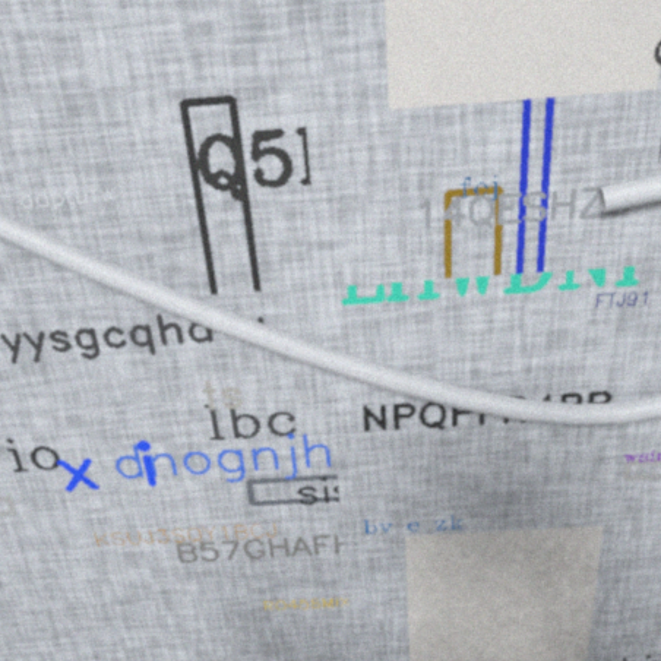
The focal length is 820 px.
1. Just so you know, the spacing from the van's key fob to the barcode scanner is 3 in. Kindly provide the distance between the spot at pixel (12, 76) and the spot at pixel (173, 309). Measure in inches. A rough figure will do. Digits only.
3
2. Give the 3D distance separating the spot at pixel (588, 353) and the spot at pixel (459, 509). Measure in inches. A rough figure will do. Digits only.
3
